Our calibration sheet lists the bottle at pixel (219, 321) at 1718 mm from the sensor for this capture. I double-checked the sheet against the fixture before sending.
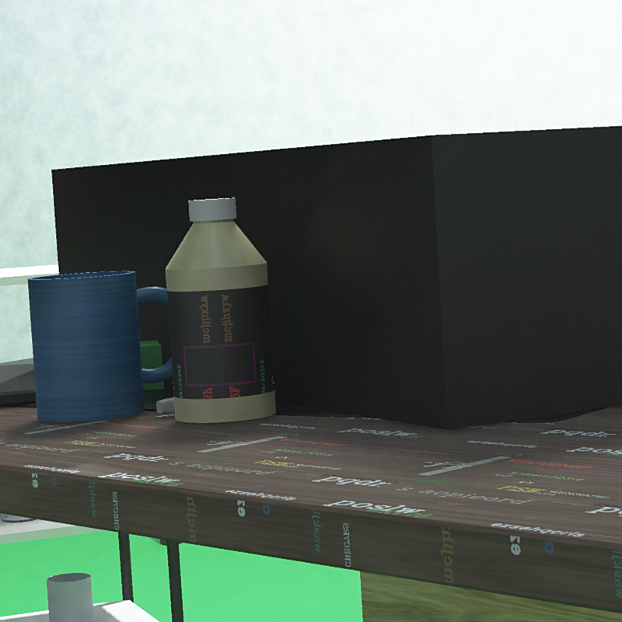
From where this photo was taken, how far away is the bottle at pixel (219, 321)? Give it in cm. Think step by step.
Depth = 171.8 cm (from the question)
There's nothing to calculate: the depth is 171.8 cm.
